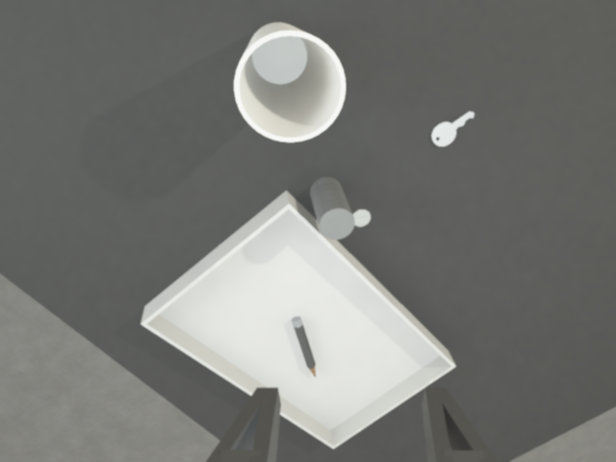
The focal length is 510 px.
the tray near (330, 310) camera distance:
57.2 cm
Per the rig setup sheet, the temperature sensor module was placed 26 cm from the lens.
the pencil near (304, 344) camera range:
57.9 cm
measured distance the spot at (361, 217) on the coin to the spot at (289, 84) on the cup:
15.5 cm
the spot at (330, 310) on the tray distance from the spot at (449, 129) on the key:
23.6 cm
